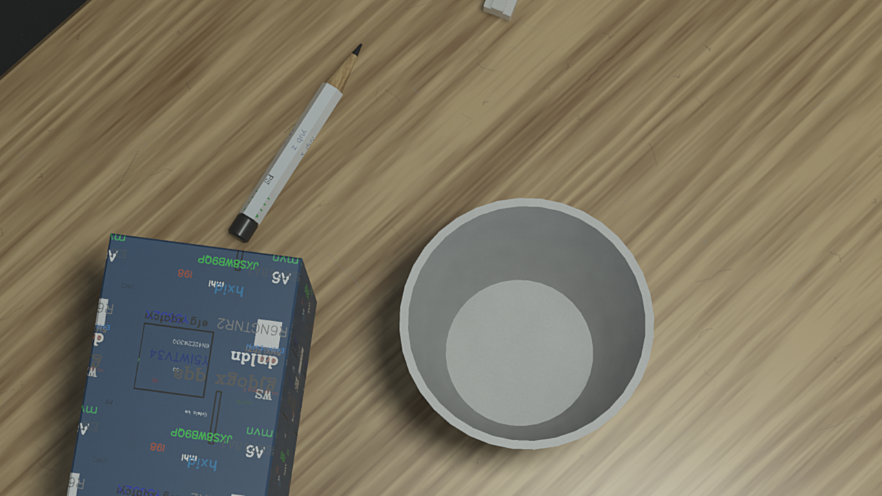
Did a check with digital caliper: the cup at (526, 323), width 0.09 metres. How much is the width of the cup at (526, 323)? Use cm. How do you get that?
Real size = 9.0 cm (as stated)
No estimate is needed, so the answer is 9.0 cm.
